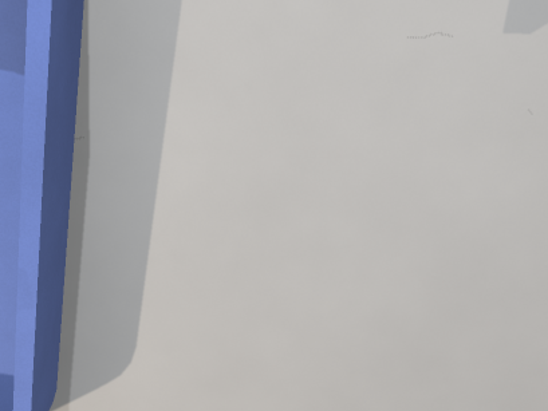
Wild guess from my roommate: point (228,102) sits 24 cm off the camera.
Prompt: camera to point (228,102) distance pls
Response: Somewhere near 21.1 cm.

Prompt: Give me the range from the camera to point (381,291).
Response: About 23.9 cm from the camera.

